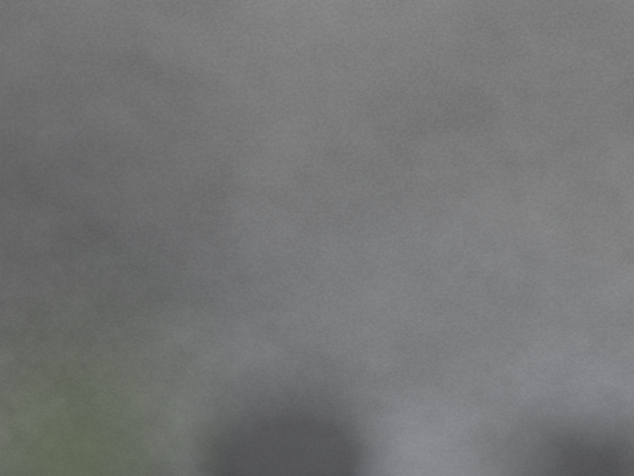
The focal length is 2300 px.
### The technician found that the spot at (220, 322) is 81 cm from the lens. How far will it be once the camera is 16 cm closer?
65 cm

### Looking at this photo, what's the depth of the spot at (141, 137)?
75.8 cm

